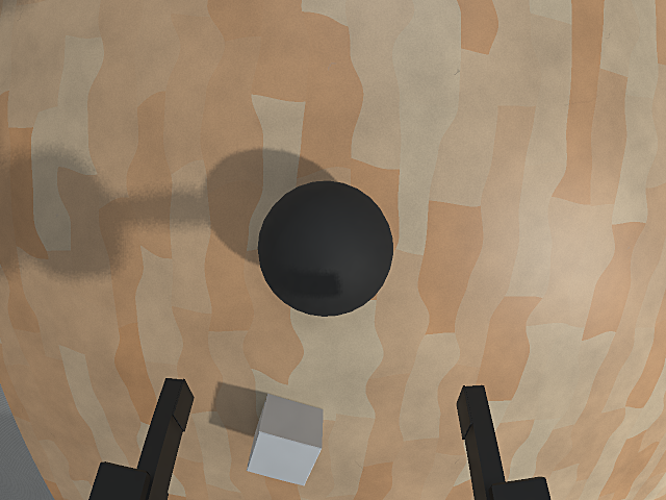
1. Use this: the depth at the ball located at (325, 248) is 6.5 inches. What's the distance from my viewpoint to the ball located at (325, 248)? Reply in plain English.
6.5 inches, going by the figure you gave.
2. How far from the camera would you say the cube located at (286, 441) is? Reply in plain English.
8.9 inches from the camera.
